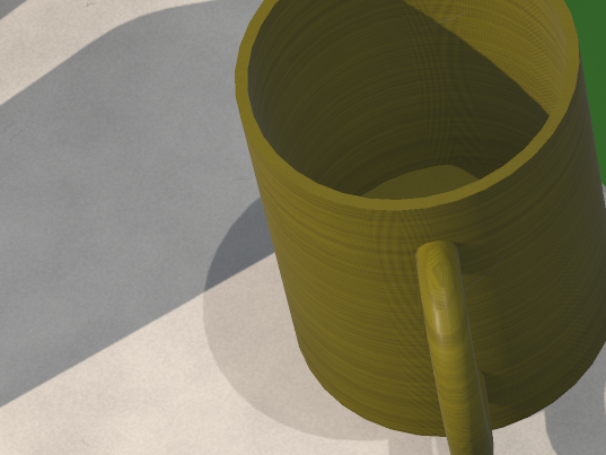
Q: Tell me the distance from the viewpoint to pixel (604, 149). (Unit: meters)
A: About 2.32 m.
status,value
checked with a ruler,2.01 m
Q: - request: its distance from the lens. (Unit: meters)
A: 2.01 m.
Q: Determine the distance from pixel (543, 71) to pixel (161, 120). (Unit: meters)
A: About 0.11 m.
